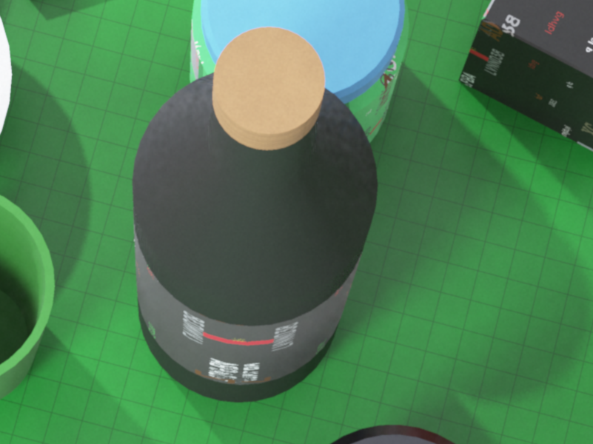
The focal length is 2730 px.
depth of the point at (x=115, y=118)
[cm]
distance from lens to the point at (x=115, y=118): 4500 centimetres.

It looks closer to 103.9 centimetres, so I'd double-check that 4500 centimetres.

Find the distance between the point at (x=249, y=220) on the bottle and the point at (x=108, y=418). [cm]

Roughly 23.1 centimetres

